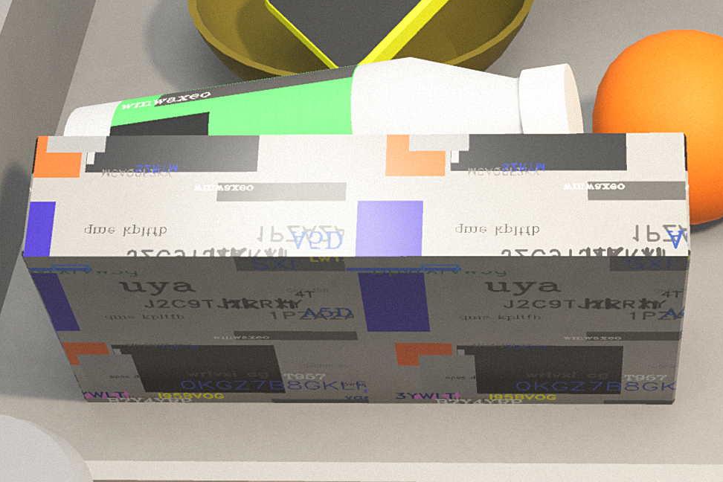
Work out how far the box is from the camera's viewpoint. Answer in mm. 610 mm
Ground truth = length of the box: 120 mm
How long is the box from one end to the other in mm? 120 mm
